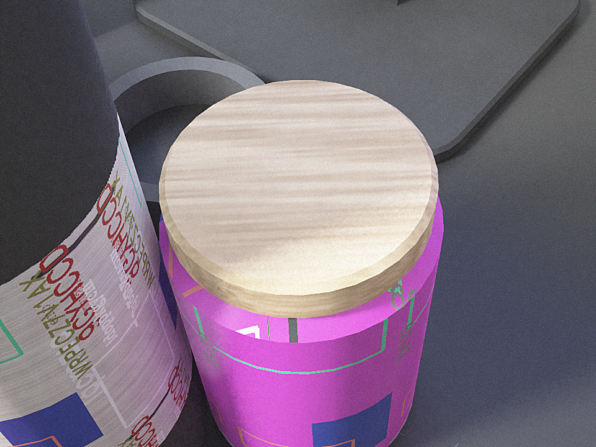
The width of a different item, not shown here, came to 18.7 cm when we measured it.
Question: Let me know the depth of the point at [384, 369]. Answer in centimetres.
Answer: 22.8 centimeters

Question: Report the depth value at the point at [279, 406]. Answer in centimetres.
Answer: 23.2 centimeters

